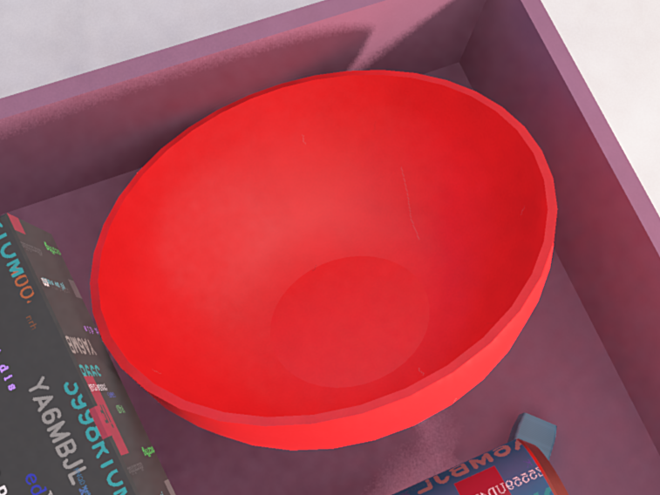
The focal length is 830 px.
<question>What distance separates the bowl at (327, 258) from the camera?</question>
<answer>35.3 cm</answer>
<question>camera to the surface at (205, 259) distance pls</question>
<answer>34.4 cm</answer>
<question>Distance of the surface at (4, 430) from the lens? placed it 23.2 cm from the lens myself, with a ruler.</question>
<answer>23.2 cm</answer>
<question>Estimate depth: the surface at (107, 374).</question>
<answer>25.8 cm</answer>
